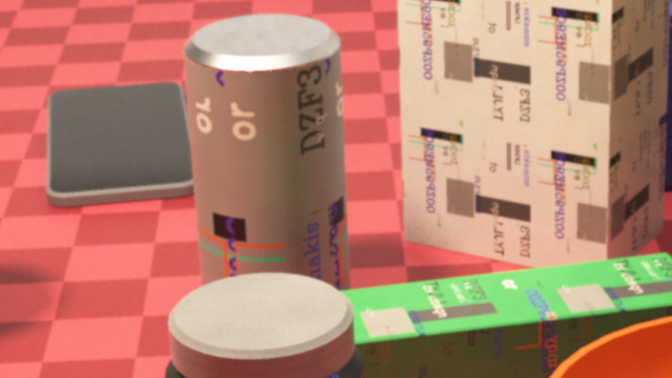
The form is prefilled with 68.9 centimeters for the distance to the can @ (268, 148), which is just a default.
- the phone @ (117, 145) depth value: 99.3 centimeters
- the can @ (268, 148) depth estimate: 77.2 centimeters
